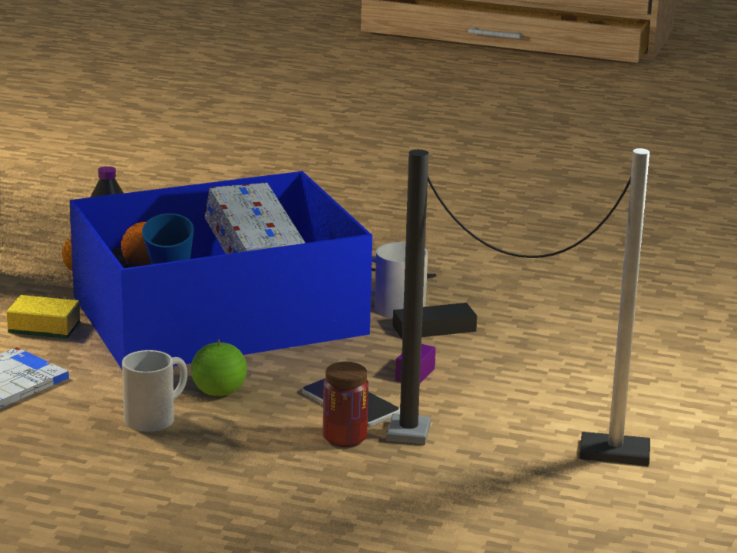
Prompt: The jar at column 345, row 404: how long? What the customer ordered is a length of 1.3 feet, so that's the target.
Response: Somewhere around 0.4 feet.

